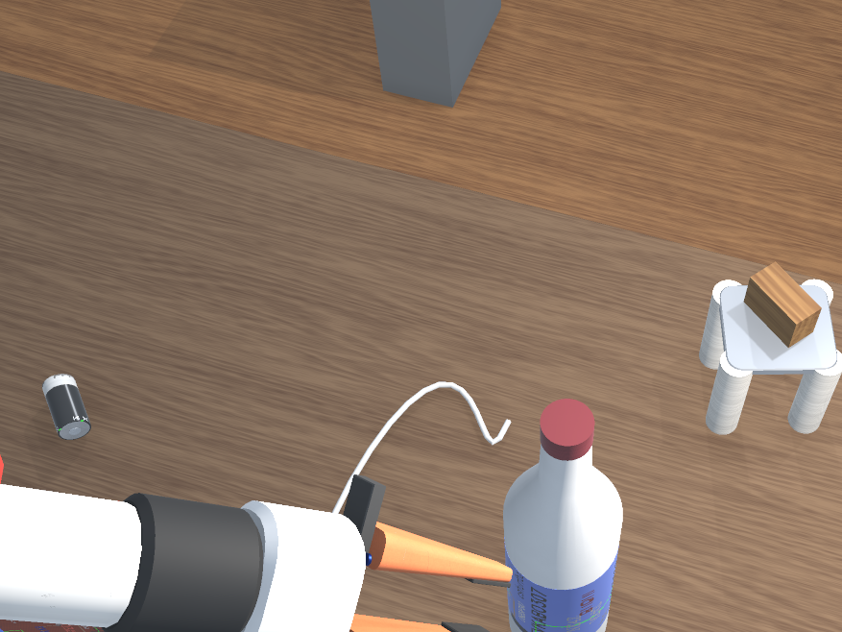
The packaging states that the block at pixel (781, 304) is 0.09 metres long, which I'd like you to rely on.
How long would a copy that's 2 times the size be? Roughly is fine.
0.18 metres
